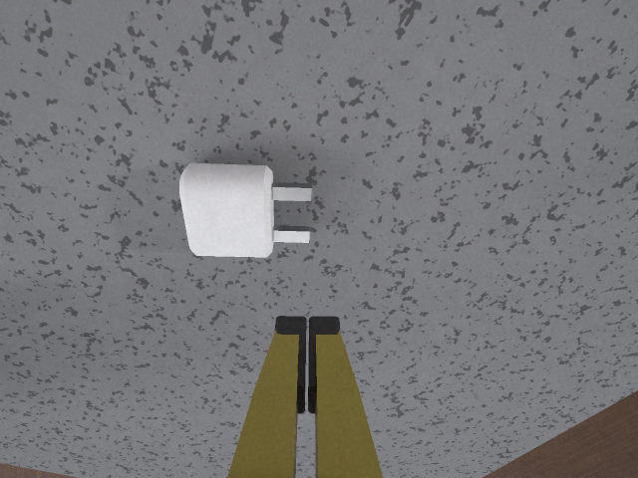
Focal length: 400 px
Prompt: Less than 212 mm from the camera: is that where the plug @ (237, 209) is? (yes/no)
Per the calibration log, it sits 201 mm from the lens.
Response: yes

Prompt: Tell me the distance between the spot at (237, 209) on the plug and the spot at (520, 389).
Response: around 299 mm

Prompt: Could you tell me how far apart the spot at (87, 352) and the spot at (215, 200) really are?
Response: around 197 mm

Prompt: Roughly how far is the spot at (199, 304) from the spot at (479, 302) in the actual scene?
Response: around 194 mm

